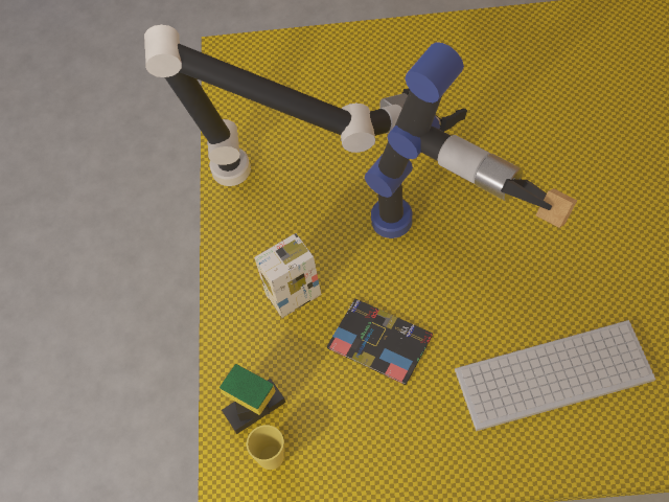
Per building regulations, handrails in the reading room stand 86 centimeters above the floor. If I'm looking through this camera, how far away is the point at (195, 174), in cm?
318
